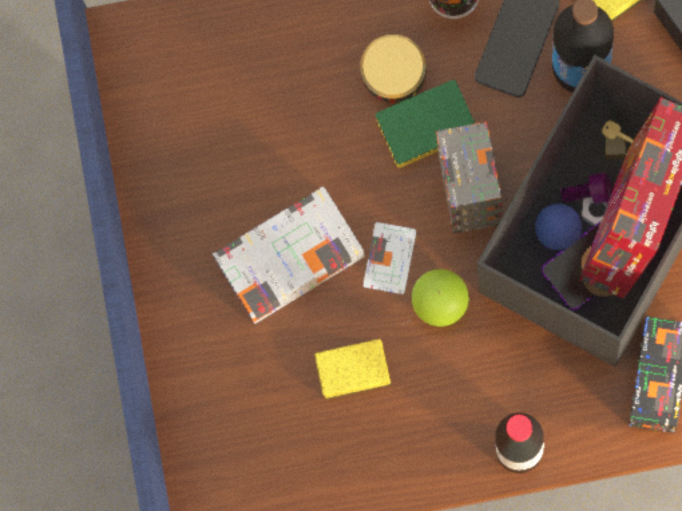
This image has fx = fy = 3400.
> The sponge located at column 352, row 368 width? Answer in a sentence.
The physical width of the sponge located at column 352, row 368 comes out to 0.06 meters.
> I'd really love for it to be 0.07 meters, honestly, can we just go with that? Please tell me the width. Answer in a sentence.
The sponge located at column 352, row 368 measures 0.06 meters across.
